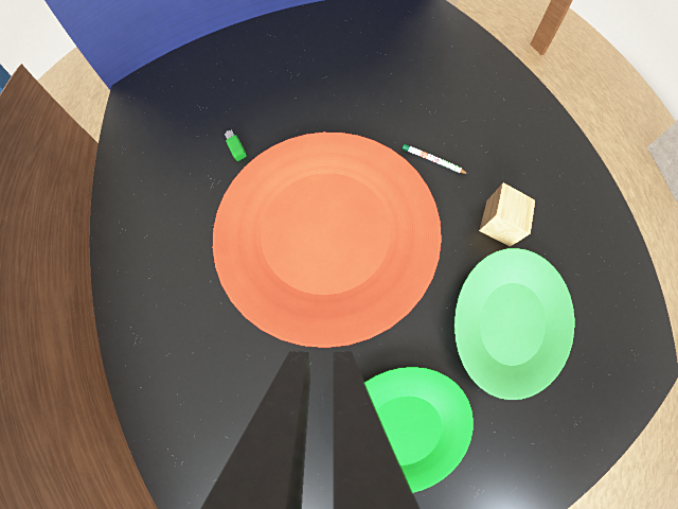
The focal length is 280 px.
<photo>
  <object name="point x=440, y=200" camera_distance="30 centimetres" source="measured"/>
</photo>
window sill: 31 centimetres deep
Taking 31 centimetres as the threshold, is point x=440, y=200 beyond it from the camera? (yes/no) no
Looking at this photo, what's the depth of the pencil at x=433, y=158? 31 centimetres
